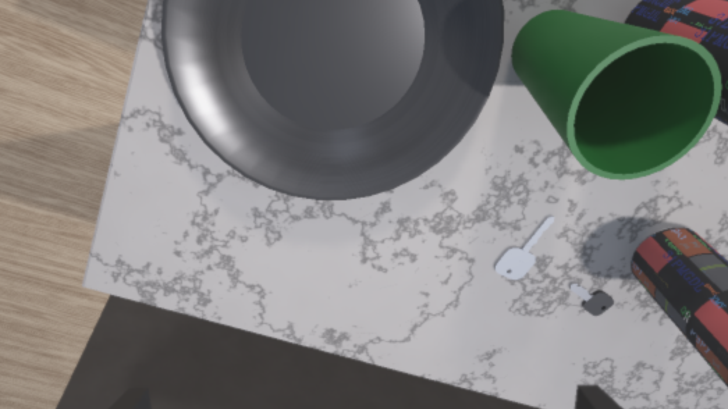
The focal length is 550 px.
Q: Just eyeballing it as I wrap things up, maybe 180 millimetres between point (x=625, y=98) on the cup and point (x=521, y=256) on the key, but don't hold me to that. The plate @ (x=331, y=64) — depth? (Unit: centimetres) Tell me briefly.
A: About 33 cm from the camera.
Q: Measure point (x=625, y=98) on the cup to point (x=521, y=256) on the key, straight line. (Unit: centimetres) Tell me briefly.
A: ~15.1 cm
